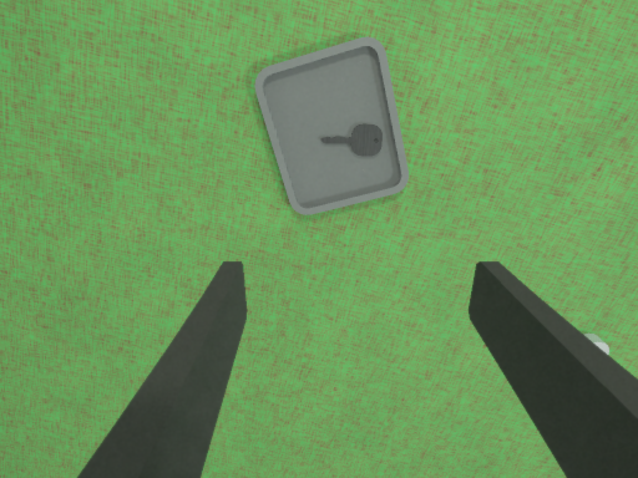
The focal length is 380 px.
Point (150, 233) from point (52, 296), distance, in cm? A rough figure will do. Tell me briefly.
About 14 cm apart.

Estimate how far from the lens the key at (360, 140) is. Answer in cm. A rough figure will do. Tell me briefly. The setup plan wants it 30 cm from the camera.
Around 32 cm.

